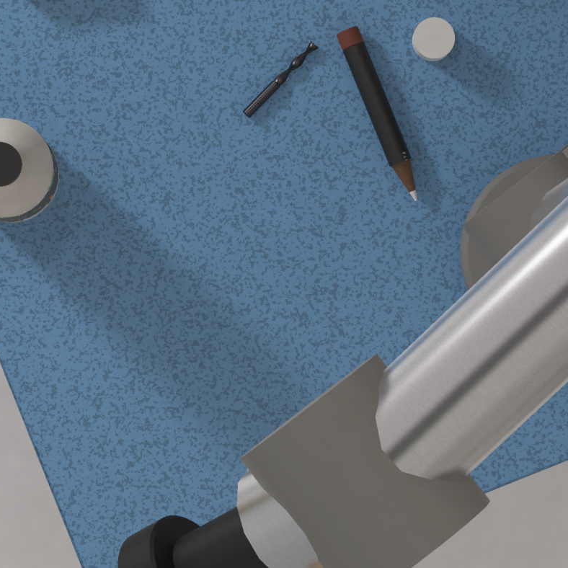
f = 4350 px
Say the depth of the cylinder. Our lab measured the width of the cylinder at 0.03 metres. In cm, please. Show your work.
True size = 3.0 cm (as stated)
Opposite edges: (415, 30), (451, 48)
Size in pixels = sqrt((451 - 415)**2 + (48 - 30)**2) = 40 px
Depth = focal length * true size / size in pixels = 4350 * 3.0 / 40 = 326.2 cm
